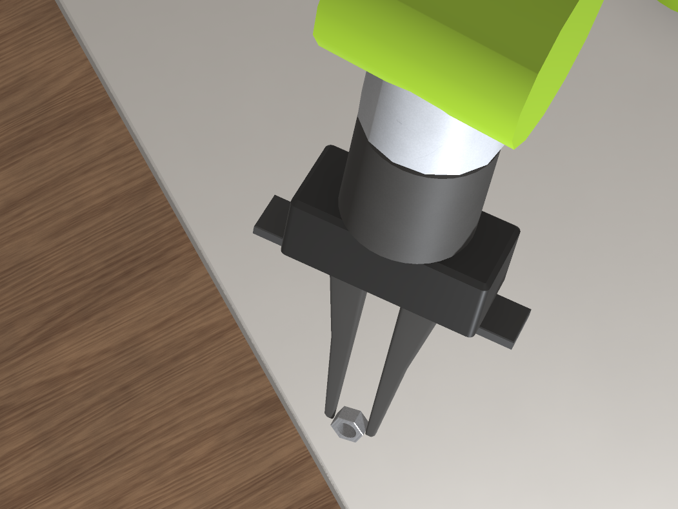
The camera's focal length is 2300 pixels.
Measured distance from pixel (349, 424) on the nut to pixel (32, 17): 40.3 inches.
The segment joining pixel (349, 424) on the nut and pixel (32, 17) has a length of 40.3 inches.
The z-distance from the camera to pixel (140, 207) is 74.4 inches.
